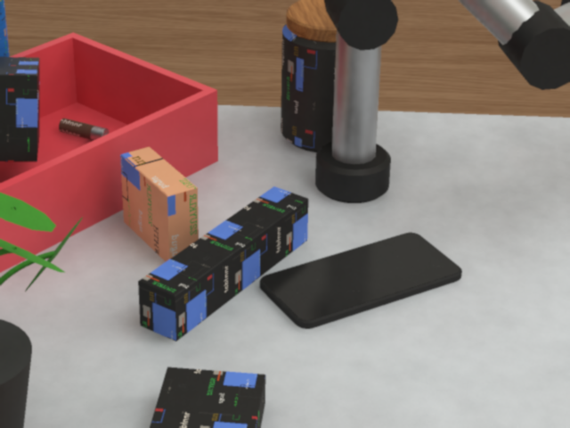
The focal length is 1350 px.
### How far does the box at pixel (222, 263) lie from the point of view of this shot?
41.9 inches

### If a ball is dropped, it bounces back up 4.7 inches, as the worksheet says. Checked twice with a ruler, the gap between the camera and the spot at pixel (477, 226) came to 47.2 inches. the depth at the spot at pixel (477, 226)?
47.2 inches

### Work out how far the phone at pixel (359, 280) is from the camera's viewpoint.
43.6 inches

